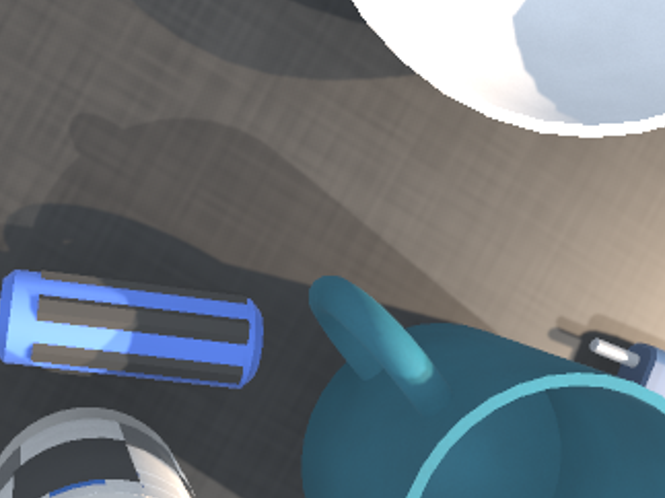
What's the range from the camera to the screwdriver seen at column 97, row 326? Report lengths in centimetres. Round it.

Along the camera's viewing axis, the screwdriver seen at column 97, row 326 is 27 cm out.

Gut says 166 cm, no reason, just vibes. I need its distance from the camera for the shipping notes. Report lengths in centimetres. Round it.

The camera is separated from the screwdriver seen at column 97, row 326 by 27 cm.

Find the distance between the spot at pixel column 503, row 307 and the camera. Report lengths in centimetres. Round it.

Seen from the camera, the spot at pixel column 503, row 307 lies at a depth of 33 cm.

